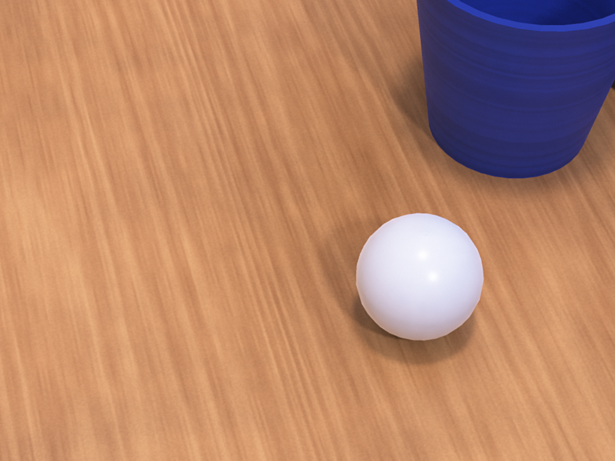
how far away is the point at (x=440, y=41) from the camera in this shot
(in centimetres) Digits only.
47.4
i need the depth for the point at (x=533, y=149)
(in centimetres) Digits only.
49.8
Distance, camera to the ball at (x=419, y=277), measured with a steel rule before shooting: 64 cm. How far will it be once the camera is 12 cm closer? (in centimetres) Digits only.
52
